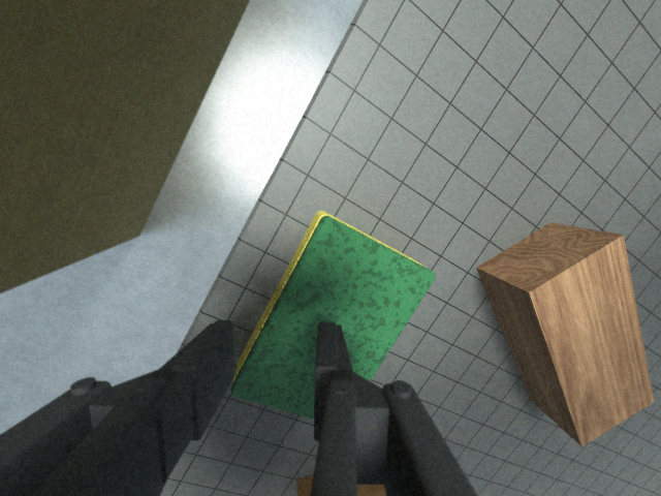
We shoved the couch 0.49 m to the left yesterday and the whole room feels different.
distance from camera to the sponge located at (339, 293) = 0.12 m.
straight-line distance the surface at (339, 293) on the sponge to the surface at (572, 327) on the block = 0.121 m.
